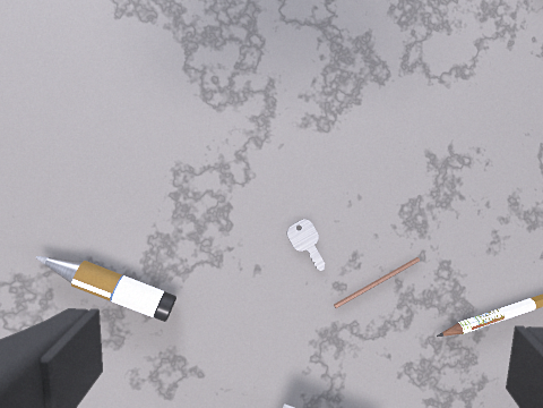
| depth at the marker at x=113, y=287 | 301 mm. |
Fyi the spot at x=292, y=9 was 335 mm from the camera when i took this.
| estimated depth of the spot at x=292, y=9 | 335 mm. |
